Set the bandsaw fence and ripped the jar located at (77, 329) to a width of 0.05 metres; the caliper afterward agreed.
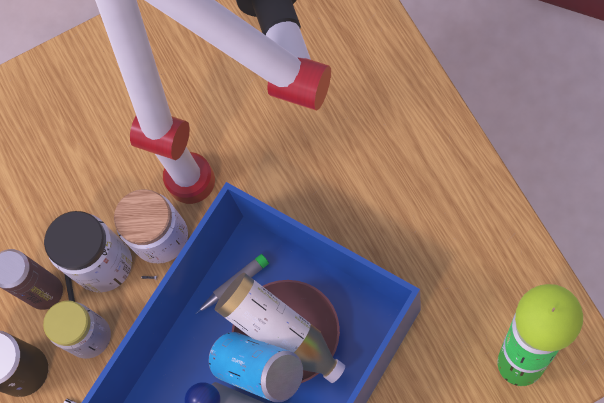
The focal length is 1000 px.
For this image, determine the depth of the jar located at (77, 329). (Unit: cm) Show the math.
Real span ~ 5.0 cm, as given
Endpoints: (65, 350), (88, 308)
Span in the image = sqrt((88 - 65)**2 + (350 - 308)**2) = 48 px
Depth = focal length * real span / span in the image = 1000 * 5.0 / 48 = 104.2 cm
